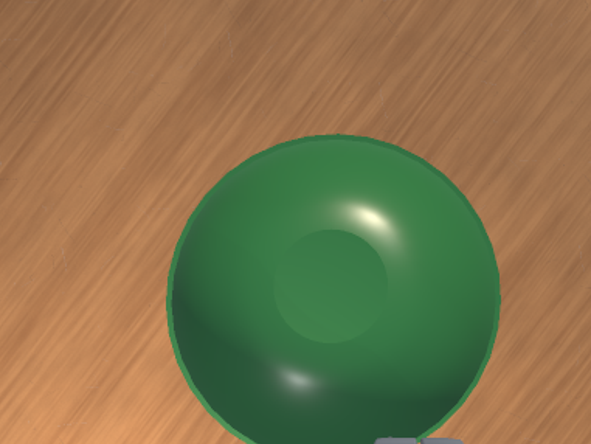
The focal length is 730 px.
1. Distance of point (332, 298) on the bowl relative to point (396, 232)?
5.9 centimetres
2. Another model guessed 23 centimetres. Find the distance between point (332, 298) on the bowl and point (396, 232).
5.9 centimetres
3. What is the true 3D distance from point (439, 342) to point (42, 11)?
31.5 centimetres
